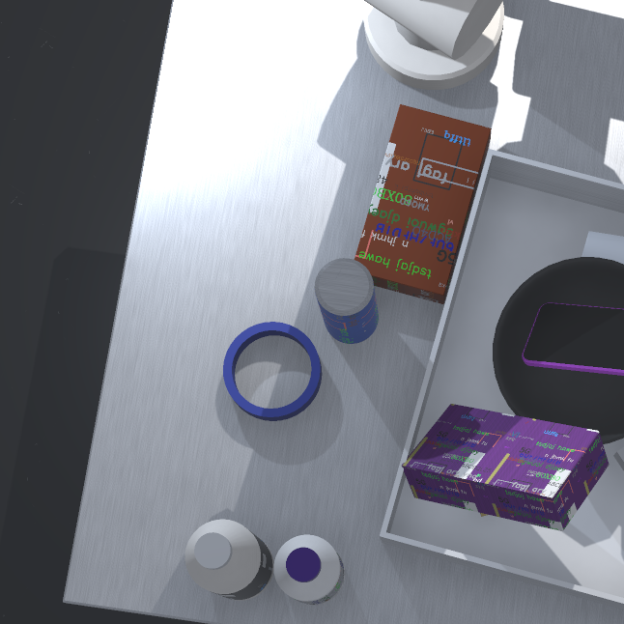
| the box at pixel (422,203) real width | 0.3 feet |
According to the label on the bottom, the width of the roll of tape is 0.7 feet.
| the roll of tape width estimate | 0.7 feet |
